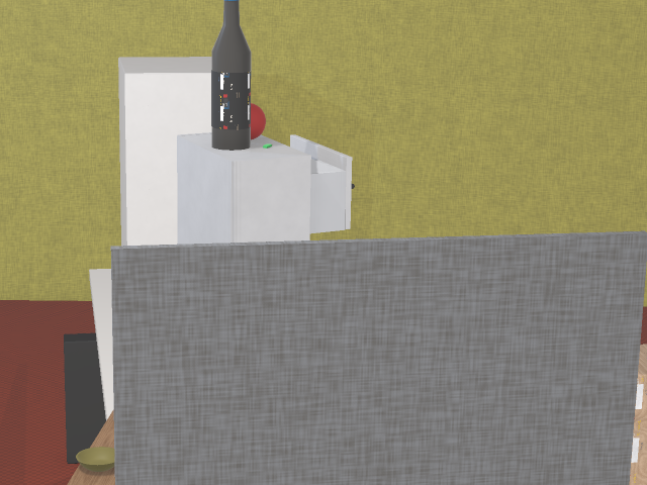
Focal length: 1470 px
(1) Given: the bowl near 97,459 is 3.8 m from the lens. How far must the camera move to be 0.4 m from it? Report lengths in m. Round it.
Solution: 3.4
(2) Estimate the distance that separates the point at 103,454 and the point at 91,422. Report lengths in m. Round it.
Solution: 2.4
